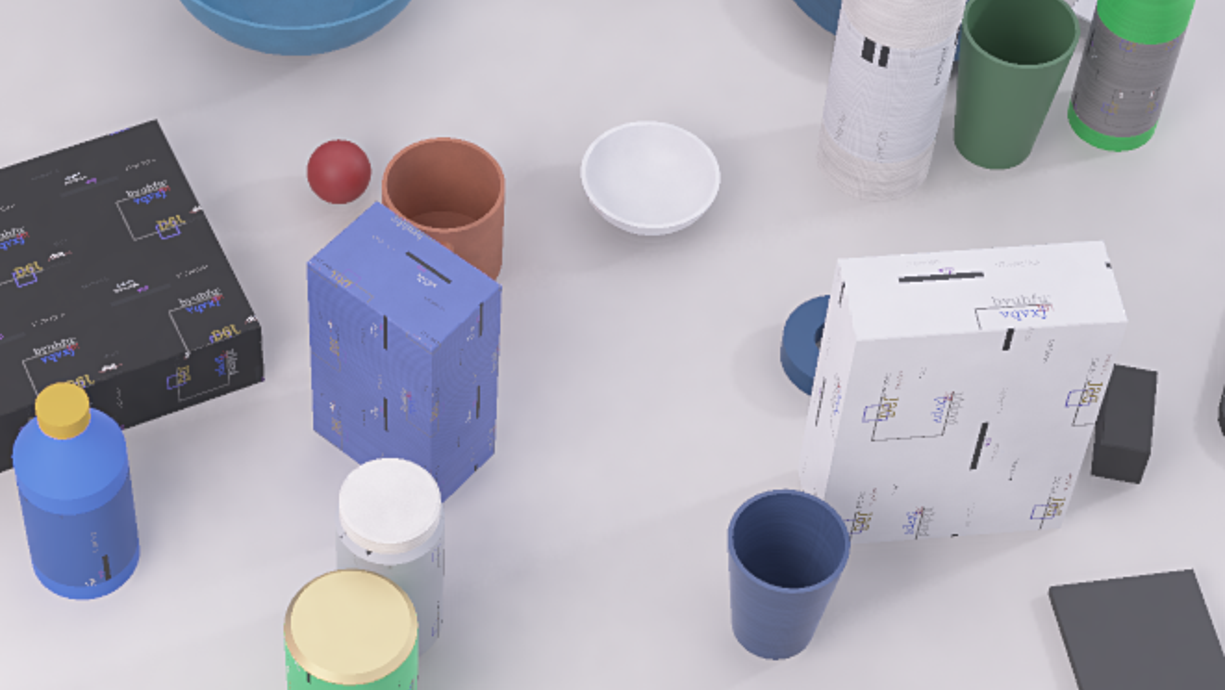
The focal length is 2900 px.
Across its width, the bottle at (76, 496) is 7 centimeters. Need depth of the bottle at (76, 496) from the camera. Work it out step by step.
Physical span = 7.0 cm (from the question)
Opposite edges: (21, 500), (131, 481)
Span in pixels = sqrt((131 - 21)^2 + (500 - 481)^2) = 112 px
Depth = focal length * physical span / span in pixels = 2900 * 7.0 / 112 = 181.2 cm
